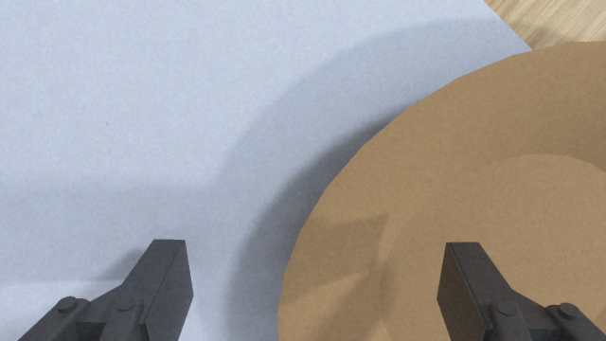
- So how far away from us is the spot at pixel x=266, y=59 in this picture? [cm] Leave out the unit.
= 13
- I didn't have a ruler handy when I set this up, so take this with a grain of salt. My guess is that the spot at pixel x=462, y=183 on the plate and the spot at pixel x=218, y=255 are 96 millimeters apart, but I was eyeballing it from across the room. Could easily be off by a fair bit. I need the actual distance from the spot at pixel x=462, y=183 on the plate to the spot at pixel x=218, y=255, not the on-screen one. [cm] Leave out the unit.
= 9
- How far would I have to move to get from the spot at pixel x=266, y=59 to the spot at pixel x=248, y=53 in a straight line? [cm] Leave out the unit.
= 0.6
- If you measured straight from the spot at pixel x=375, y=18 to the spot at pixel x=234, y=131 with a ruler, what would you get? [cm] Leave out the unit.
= 5.5
